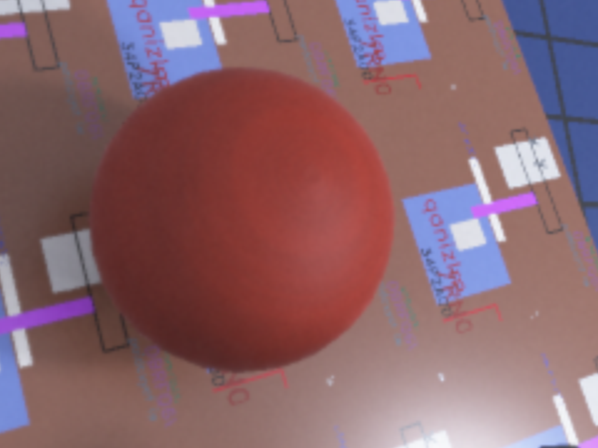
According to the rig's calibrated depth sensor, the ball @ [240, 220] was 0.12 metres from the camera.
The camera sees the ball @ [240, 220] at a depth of 0.12 metres.
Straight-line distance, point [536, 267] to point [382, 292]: 0.043 metres.
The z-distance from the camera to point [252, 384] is 0.167 metres.
